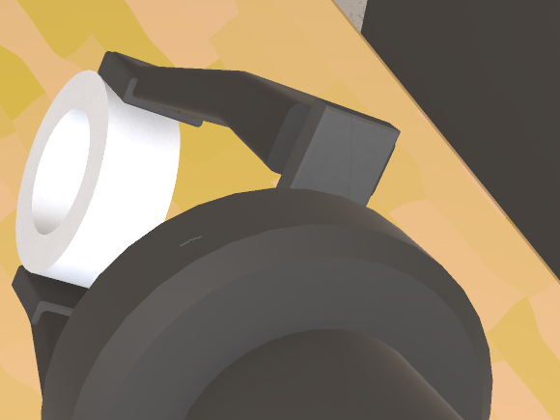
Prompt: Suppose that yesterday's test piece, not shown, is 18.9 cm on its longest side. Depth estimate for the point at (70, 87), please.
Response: 40 cm.

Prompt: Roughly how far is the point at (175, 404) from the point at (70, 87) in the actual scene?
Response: 15 cm.

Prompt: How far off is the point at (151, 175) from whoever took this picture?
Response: 37.4 cm.

